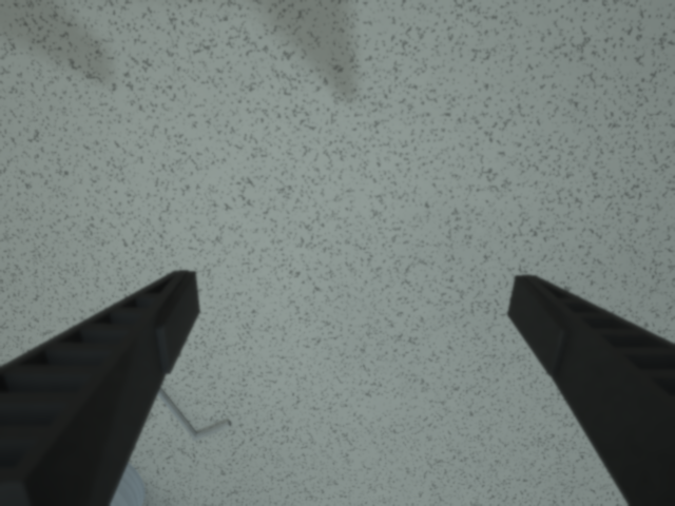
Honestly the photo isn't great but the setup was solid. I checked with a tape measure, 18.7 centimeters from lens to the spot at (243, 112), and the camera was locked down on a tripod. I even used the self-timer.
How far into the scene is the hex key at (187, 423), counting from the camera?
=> 24.7 centimeters
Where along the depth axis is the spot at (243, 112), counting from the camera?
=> 18.7 centimeters
